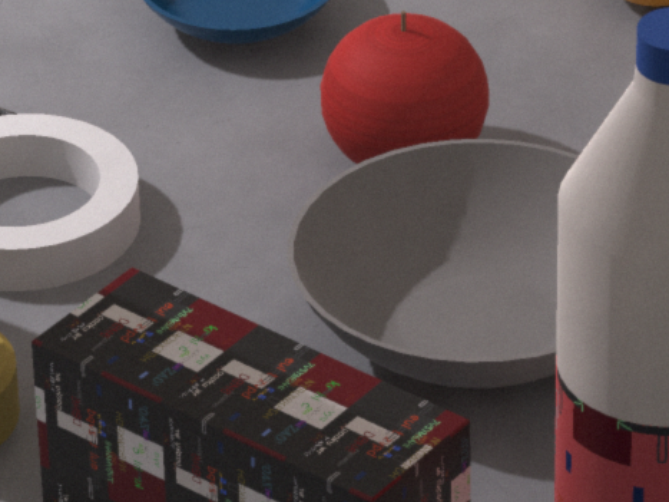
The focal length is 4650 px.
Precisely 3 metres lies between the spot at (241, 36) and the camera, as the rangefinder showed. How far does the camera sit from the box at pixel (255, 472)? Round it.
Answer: 2.5 metres
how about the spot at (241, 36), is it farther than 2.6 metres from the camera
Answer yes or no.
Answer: yes
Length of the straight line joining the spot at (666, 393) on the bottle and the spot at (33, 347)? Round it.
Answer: 0.4 metres
